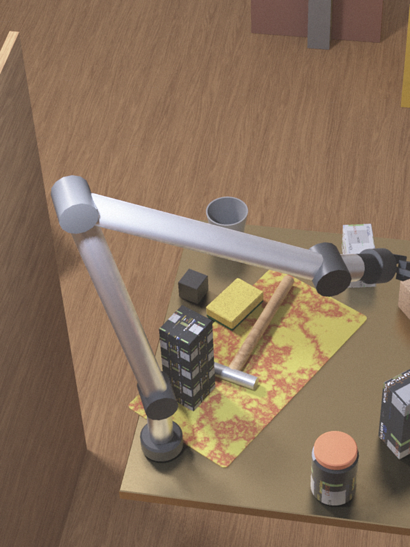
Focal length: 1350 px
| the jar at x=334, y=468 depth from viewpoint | 7.8 feet |
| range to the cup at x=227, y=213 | 9.7 feet |
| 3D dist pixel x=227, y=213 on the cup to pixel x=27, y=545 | 3.1 feet |
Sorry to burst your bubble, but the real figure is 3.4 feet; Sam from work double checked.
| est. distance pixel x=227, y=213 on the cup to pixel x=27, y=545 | 3.4 feet |
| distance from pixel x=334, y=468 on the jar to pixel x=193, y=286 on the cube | 2.1 feet |
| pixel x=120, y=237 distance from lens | 15.5 feet |
